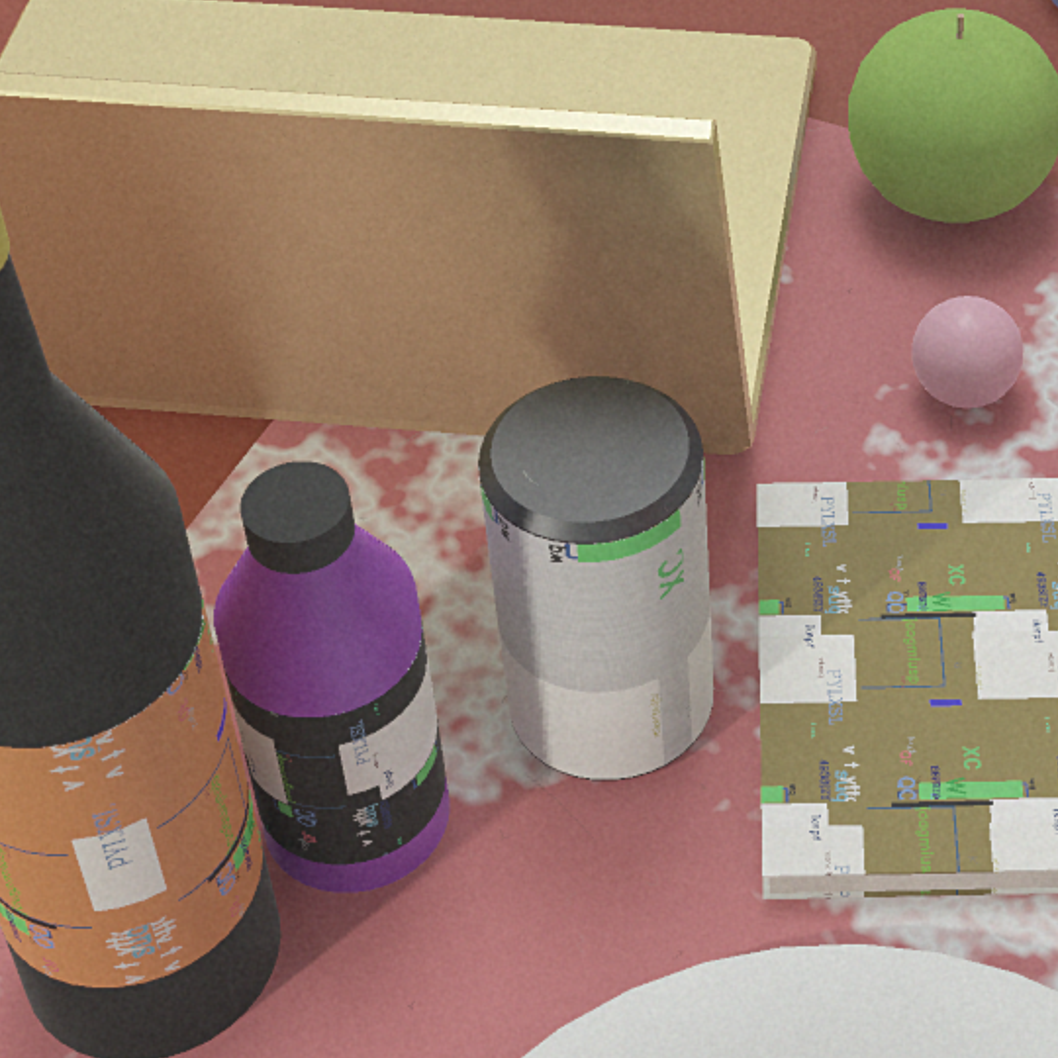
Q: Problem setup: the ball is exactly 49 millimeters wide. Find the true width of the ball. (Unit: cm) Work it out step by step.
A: Physical size = 4.9 cm (from the question)
There's nothing to calculate: the width is 4.9 cm.
